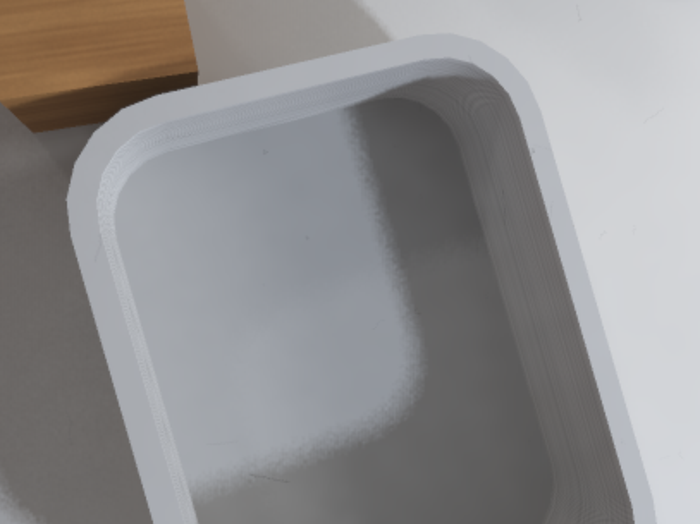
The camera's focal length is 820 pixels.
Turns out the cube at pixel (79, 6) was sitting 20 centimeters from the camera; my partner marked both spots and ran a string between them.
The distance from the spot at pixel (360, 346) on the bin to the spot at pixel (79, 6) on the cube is 12.7 centimeters.
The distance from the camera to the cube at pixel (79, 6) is 20 centimeters.
